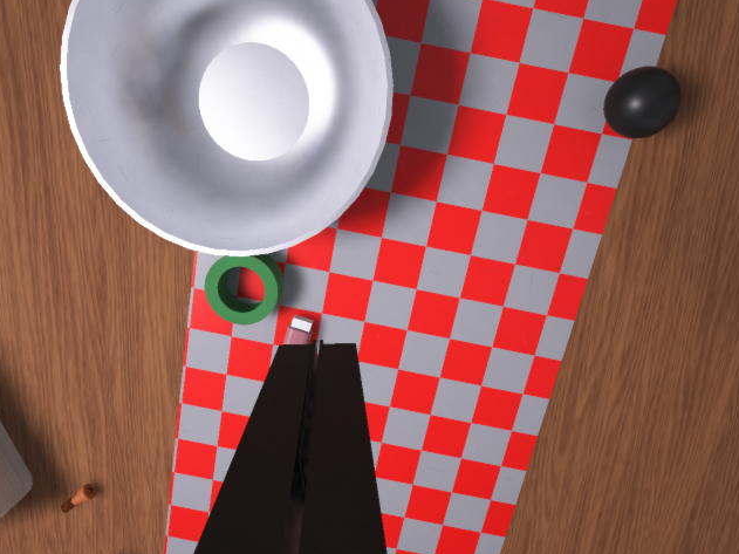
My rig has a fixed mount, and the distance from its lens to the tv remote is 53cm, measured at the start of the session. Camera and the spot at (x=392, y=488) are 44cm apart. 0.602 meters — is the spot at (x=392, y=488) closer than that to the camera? Yes.
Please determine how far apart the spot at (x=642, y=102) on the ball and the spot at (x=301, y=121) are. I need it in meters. 0.233 meters.
